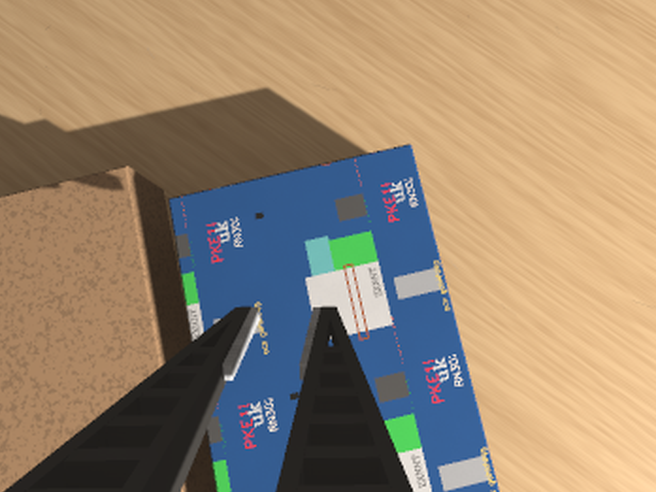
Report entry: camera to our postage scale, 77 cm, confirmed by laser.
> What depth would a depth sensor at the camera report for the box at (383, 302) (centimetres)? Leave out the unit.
21
